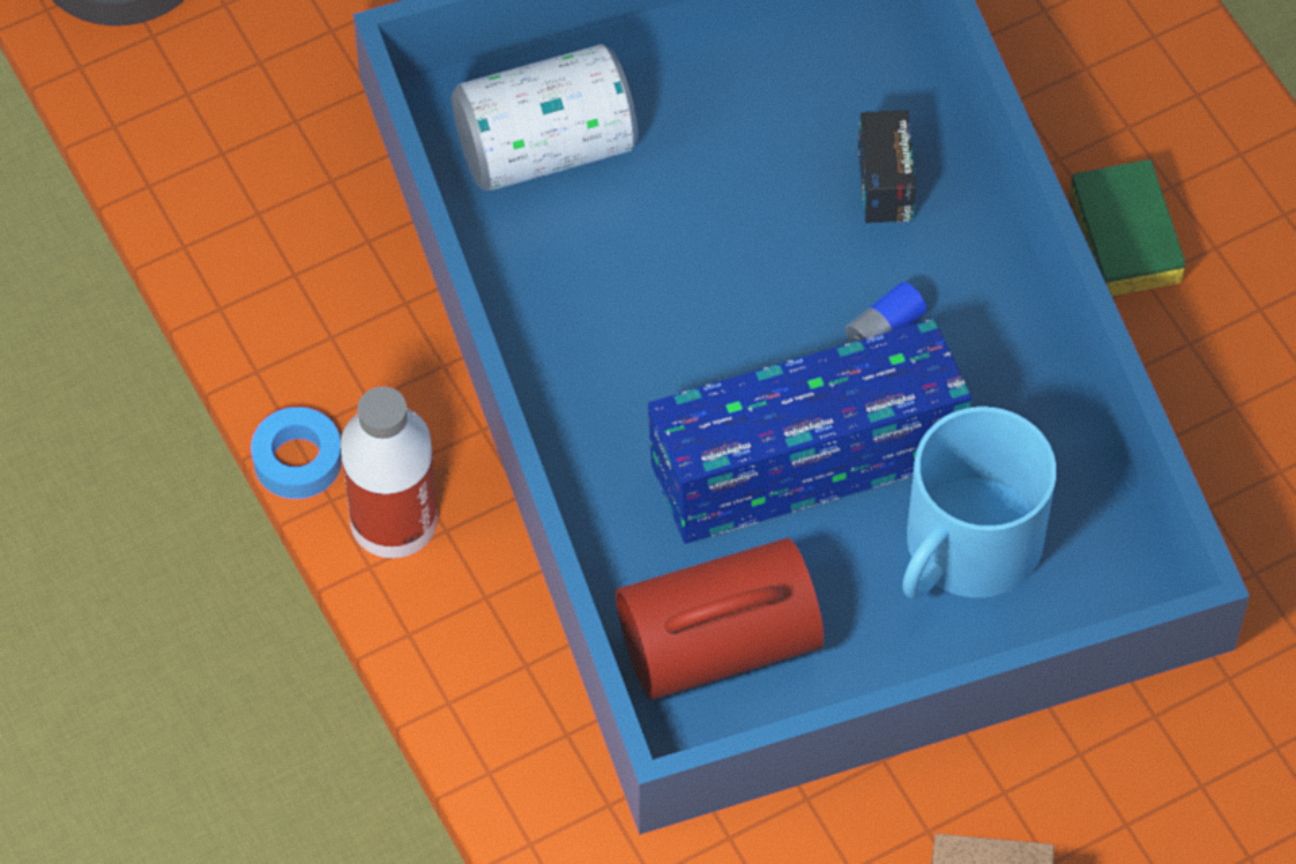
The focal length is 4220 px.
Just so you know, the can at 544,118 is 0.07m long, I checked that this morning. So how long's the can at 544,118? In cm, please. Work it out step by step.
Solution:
Physical span ≈ 7.0 cm, as given
There's nothing to calculate: the length is 7.0 cm.
